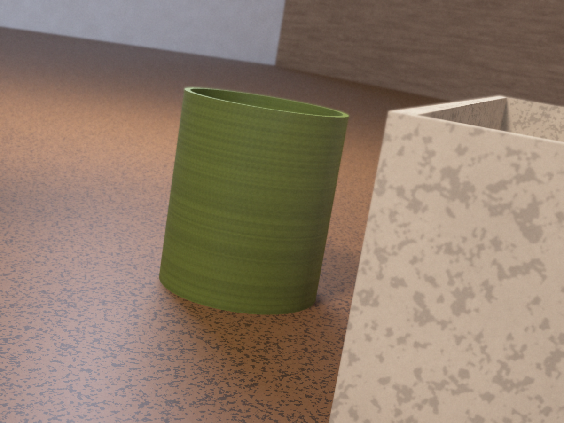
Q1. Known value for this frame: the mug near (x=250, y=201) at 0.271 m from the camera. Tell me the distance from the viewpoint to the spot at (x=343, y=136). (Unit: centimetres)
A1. The camera is separated from the spot at (x=343, y=136) by 28.9 cm.

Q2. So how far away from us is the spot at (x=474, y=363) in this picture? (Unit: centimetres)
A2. The depth at the spot at (x=474, y=363) is 12.7 cm.

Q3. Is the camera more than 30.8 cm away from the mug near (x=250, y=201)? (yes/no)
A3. no

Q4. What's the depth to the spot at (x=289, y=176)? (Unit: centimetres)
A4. The depth at the spot at (x=289, y=176) is 27.2 cm.

